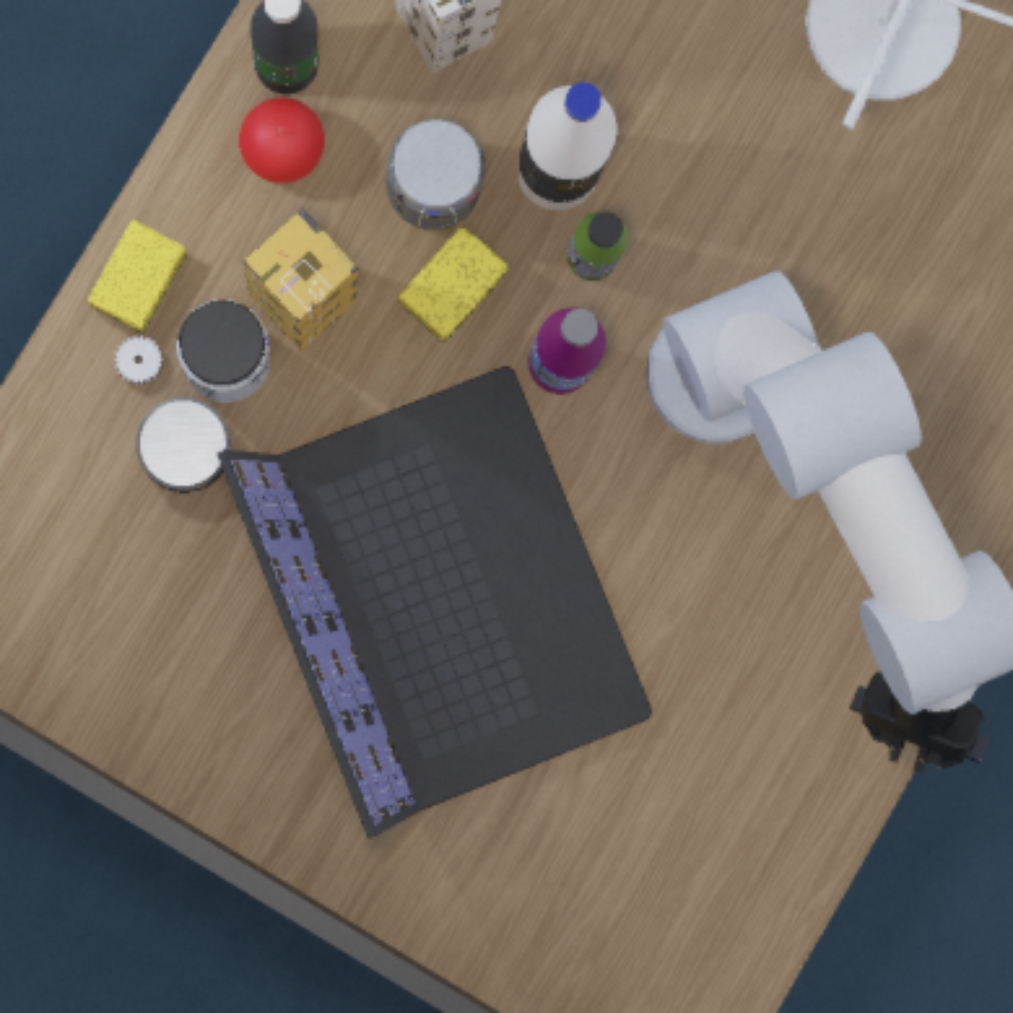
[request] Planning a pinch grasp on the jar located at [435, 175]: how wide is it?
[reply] about 0.08 m
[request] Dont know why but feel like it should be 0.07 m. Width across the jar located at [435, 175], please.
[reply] about 0.08 m
